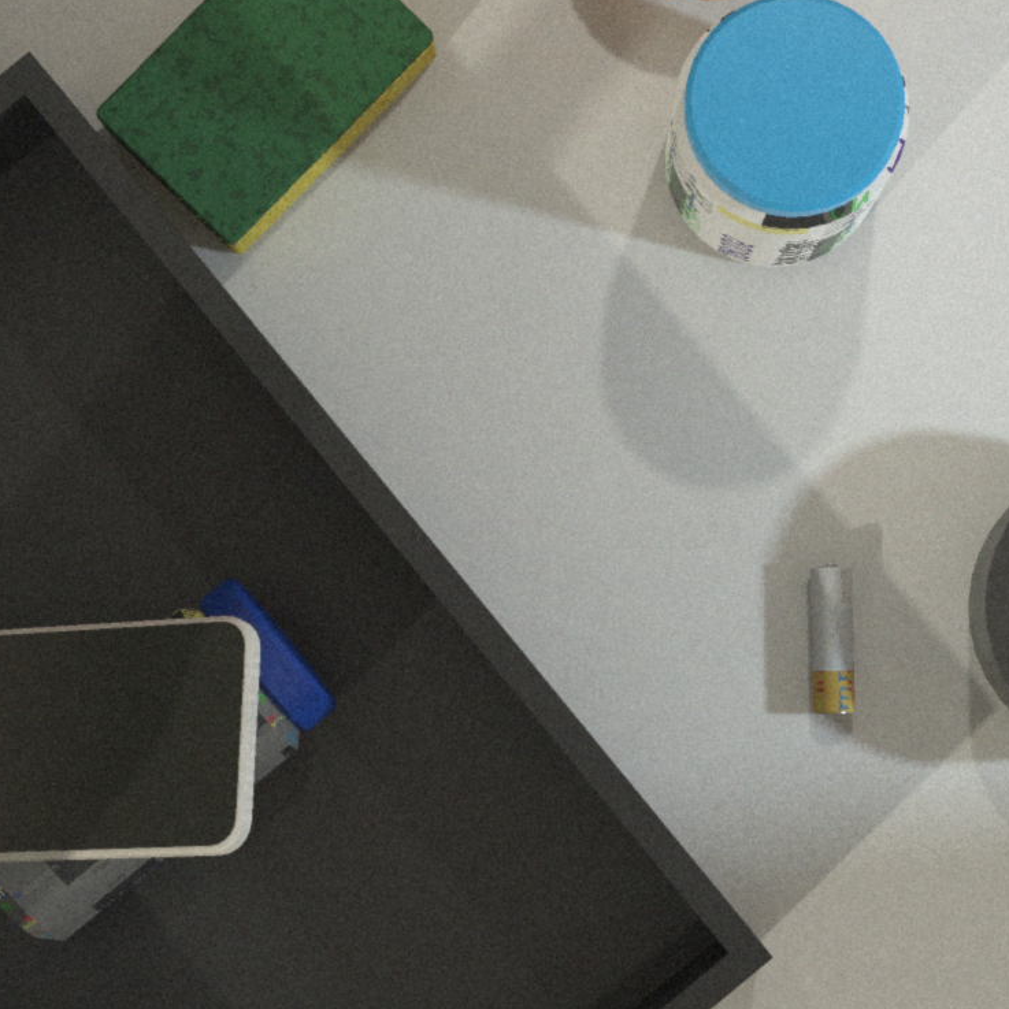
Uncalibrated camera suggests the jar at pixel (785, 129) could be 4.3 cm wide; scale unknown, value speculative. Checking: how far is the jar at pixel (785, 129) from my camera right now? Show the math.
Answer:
Actual span ~ 7.2 cm
Edge pixels: (679, 77), (886, 180)
Span in the image = sqrt((886 - 679)**2 + (180 - 77)**2) = 231 px
Focal length ~ 3420 px
Distance = focal length * actual span / span in the image = 3420 * 7.2 / 231 = 106.6 cm
